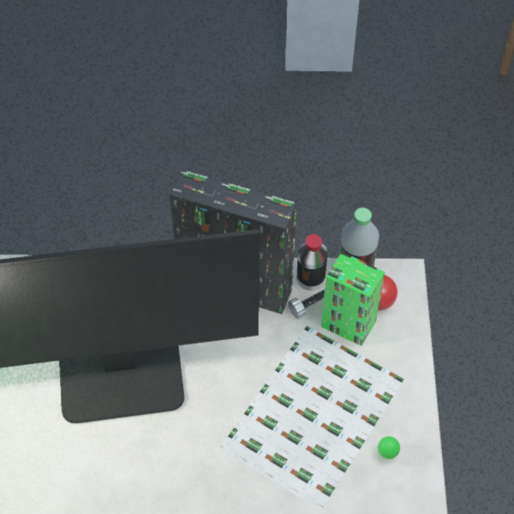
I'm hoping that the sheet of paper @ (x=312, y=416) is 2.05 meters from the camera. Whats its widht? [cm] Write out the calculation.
Depth ≈ 190.1 cm
Edges: (265, 384), (361, 445)
Size in the image = sqrt((361 - 265)^2 + (445 - 384)^2) = 114 px
Focal length ≈ 1060 px
Real size = depth * size in the image / focal length = 190.1 * 114 / 1060 = 20.4 cm
